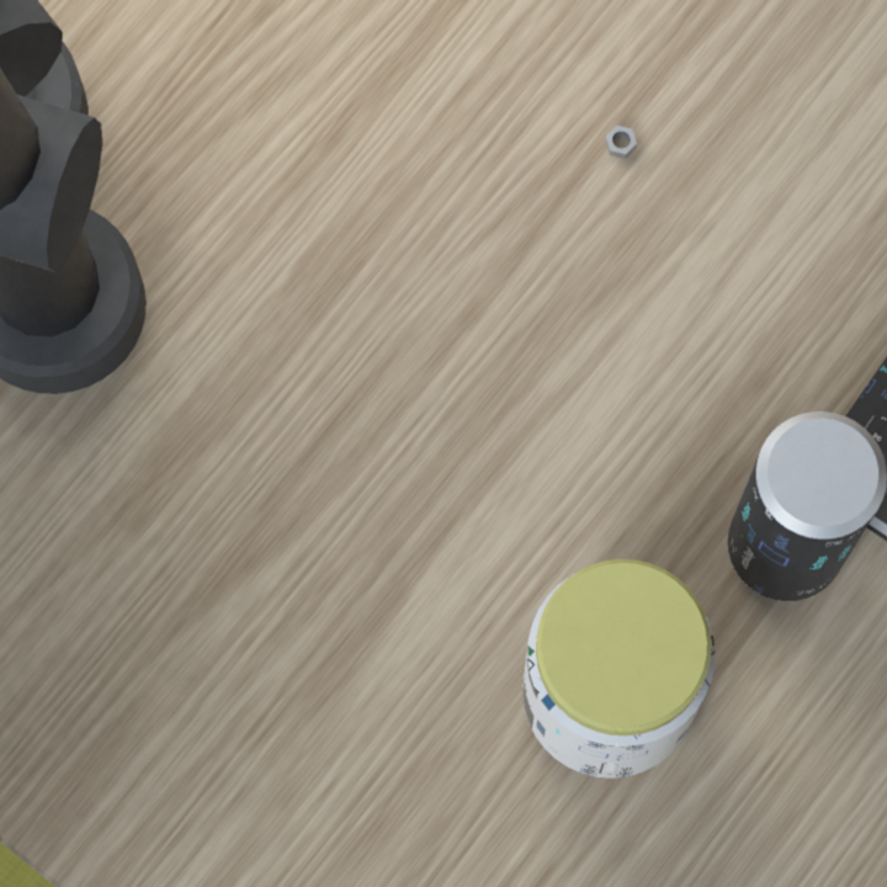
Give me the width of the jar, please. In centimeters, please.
For the jar, the width is 7.5 centimetres.
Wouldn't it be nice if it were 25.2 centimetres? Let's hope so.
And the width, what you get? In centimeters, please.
The true width of the jar is 7.5 centimetres.
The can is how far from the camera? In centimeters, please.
Measured from the camera, the can is 112 centimetres away.
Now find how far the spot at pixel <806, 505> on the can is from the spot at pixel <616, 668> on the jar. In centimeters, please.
As the crow flies, the spot at pixel <616, 668> on the jar to the spot at pixel <806, 505> on the can is 10 centimetres.
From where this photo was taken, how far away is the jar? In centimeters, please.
The range from the camera to the jar is 111.7 centimetres.
